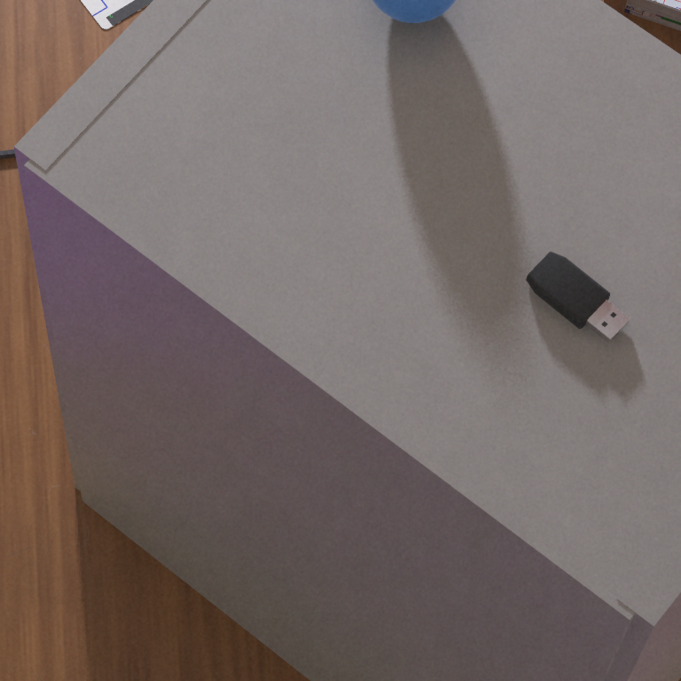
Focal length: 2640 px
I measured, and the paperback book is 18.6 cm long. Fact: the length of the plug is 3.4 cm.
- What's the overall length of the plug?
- 3.4 cm, as you mentioned.
